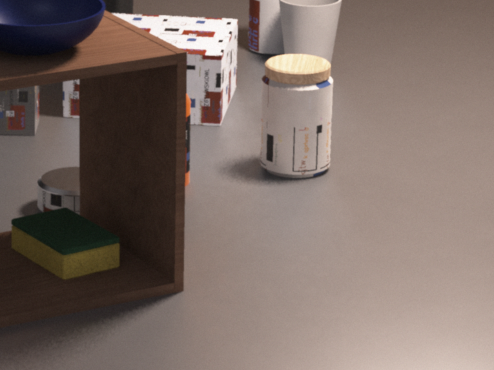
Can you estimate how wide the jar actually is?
Approximately 0.08 meters
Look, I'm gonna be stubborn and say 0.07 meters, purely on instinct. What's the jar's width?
Approximately 0.08 meters
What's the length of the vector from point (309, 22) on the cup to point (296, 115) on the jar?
Approximately 0.39 meters
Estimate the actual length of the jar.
Approximately 0.14 meters
